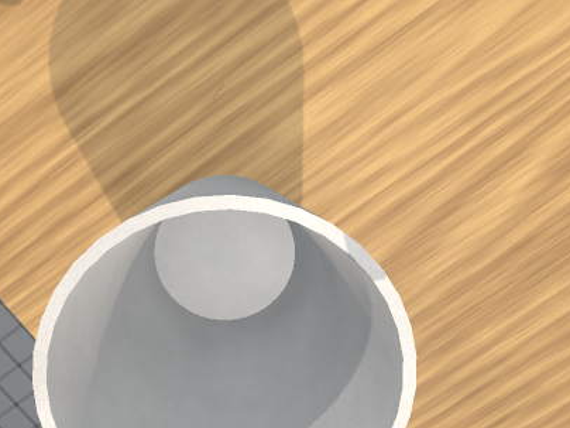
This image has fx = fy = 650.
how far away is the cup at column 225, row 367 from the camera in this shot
21.8cm

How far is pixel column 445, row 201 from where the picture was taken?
25.3cm

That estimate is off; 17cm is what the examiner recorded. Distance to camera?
17cm

